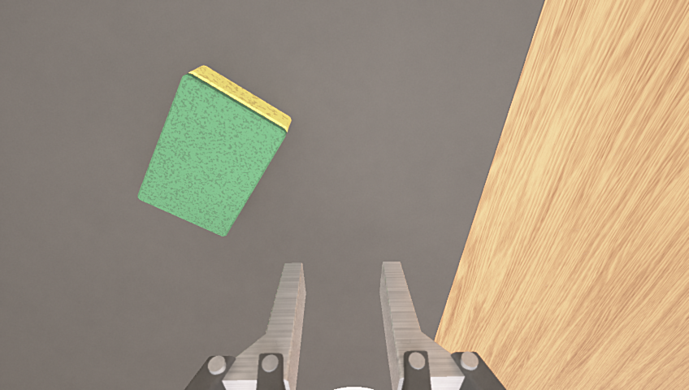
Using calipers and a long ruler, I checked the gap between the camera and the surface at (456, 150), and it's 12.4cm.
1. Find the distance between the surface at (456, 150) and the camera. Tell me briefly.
Measured from the camera, the surface at (456, 150) is 12.4cm away.
